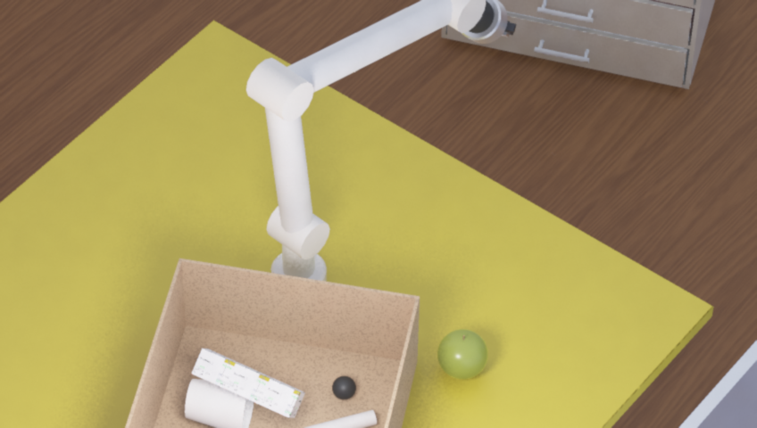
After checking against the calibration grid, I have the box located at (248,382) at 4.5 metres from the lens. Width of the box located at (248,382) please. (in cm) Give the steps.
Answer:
Depth = 450.0 cm (as stated)
Edge pixels: (242, 396), (254, 369)
Span in pixels = √((254 - 242)² + (396 - 369)²) = 30 px
Focal length ≈ 2810 px
Actual span = depth · span in pixels / focal length = 450.0 · 30 / 2810 = 4.8 cm
